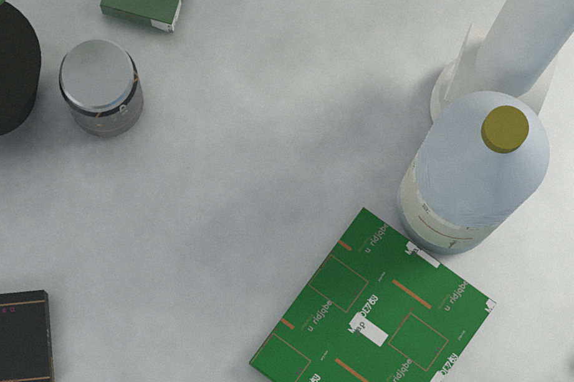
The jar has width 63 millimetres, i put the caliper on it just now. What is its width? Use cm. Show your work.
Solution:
Physical size ≈ 6.3 cm (from the question)
So the width is 6.3 cm.
